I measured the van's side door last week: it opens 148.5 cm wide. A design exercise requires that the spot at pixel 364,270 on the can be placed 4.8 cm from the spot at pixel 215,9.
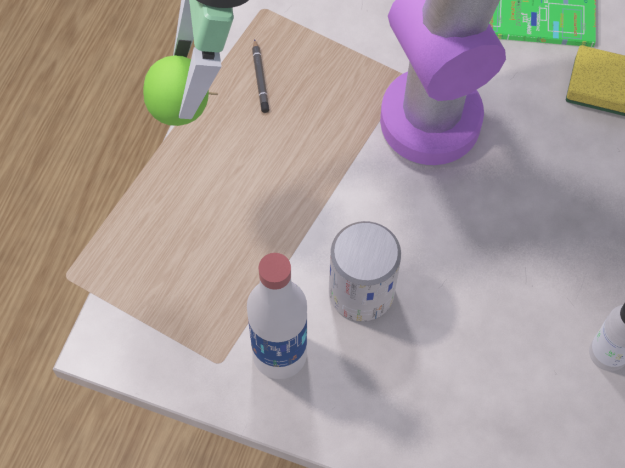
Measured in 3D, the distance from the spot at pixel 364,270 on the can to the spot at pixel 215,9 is 34 cm.
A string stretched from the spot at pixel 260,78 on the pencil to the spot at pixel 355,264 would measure 33.1 cm.
